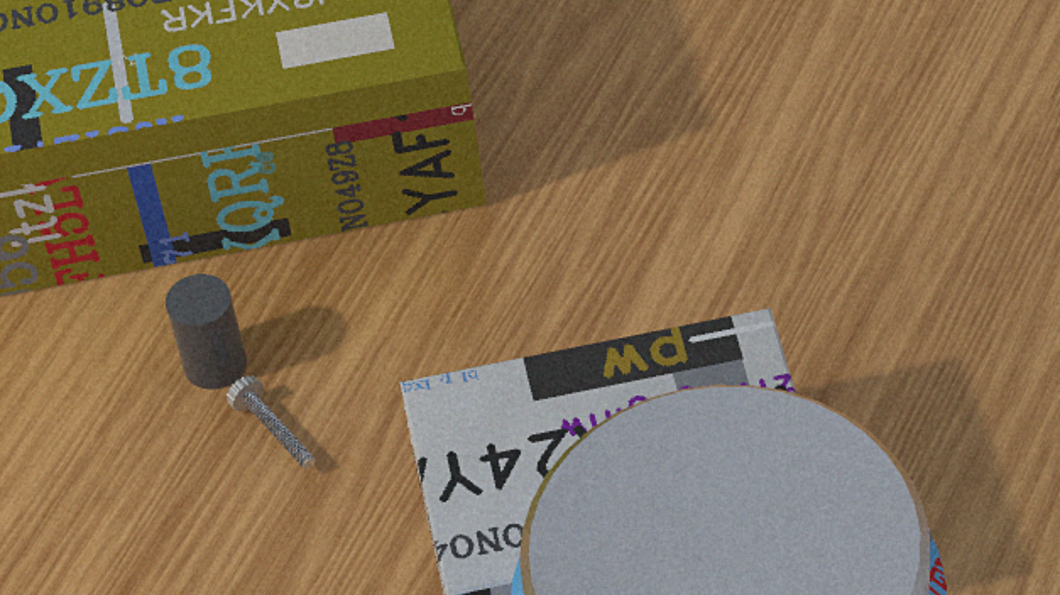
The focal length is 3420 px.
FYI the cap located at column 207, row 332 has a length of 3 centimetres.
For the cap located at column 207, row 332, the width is 1.6 centimetres.
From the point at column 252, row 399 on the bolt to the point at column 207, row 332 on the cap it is 2.1 centimetres.
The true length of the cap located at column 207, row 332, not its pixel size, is 3 centimetres.
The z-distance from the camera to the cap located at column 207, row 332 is 84.3 centimetres.
